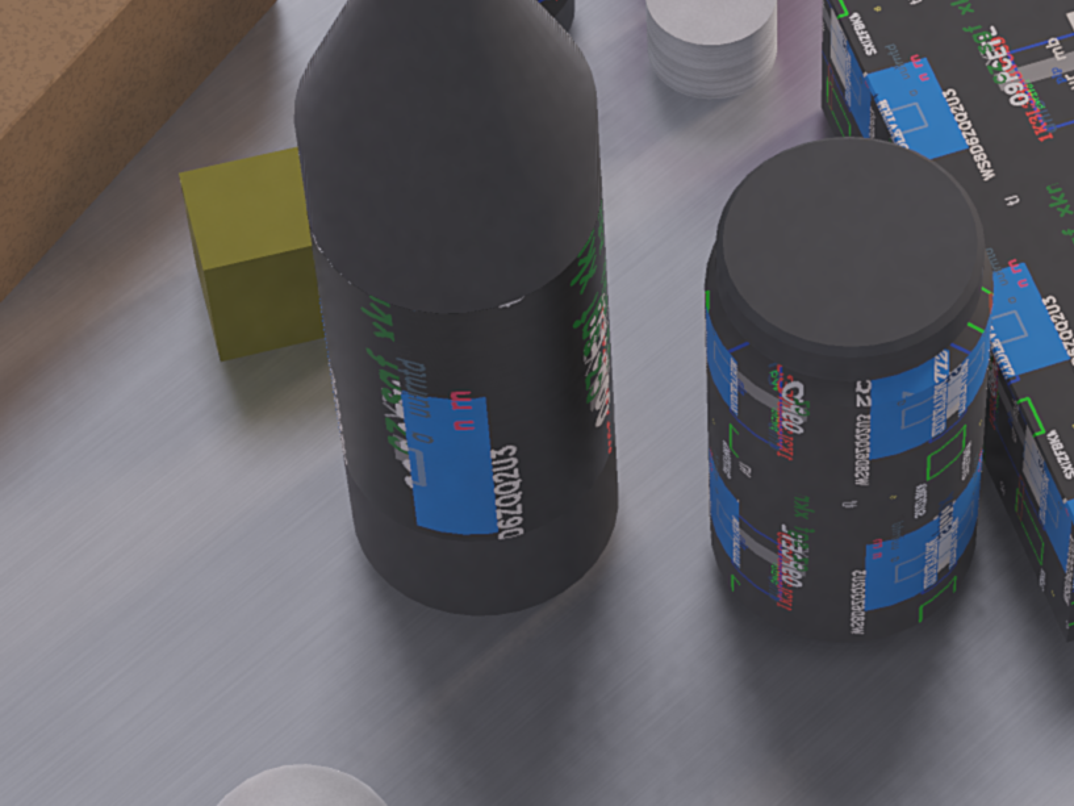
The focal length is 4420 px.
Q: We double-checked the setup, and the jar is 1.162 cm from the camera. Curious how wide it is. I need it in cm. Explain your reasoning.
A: 1.162 cm can't be right, so I'll go by the picture.
Distance ≈ 116.2 cm
Endpoints: (707, 389), (986, 389)
Apparent size = 986 - 707 = 279 px
Actual size = distance * apparent size / focal length = 116.2 * 279 / 4420 = 7.3 cm
